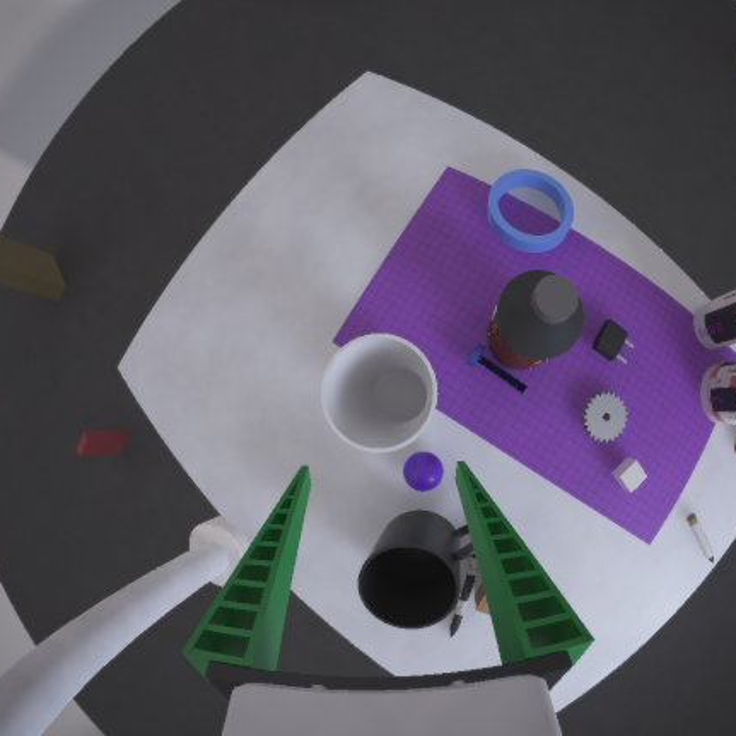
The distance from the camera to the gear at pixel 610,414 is 30.6cm.
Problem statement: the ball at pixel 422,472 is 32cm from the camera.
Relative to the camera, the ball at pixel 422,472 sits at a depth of 32cm.
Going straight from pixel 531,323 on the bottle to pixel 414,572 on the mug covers 28.2cm.
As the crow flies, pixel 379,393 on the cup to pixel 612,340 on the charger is 24.3cm.
